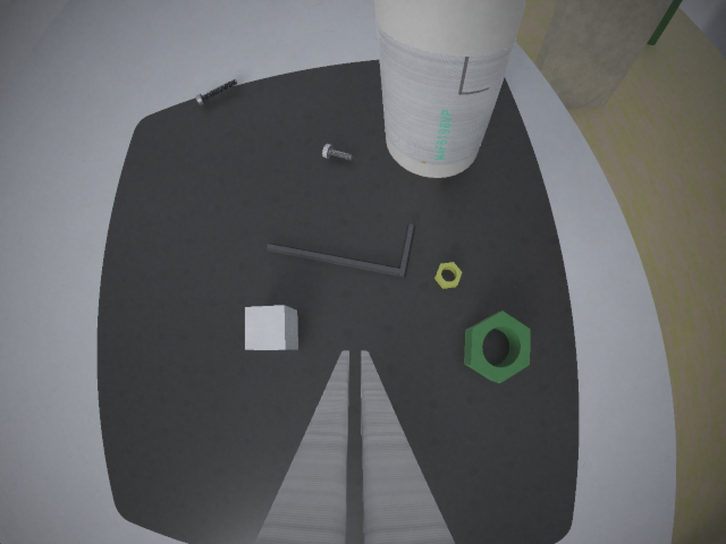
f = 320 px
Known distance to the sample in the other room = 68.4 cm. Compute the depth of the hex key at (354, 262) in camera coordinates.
The hex key at (354, 262) sits about 18.1 cm away.
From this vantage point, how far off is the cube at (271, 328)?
Roughly 15.8 cm.
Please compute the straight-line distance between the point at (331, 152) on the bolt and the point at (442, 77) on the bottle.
Close to 10.1 cm.
